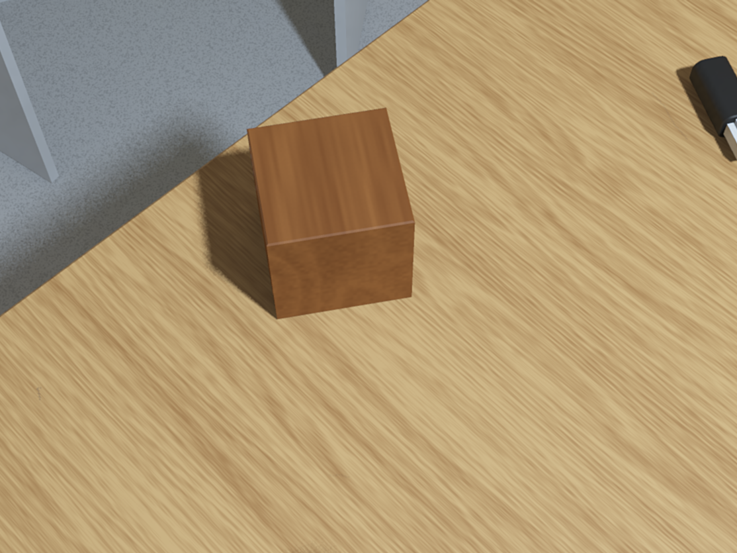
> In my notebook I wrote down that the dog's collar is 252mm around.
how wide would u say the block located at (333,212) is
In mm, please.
approx. 55mm
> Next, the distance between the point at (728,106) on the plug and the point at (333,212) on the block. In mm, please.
approx. 188mm
